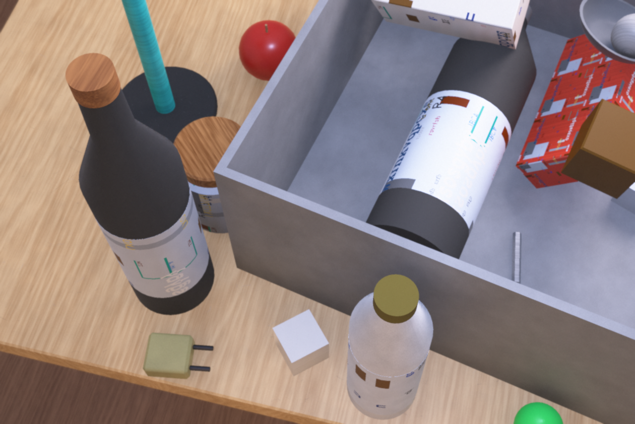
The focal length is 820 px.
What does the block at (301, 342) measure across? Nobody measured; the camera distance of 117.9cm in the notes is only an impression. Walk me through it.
Depth ≈ 70.1 cm
Endpoints: (280, 353), (321, 331)
Size in pixels = √((321 - 280)² + (353 - 331)²) = 47 px
Real size = depth · size in pixels / focal length = 70.1 · 47 / 820 = 4.0 cm
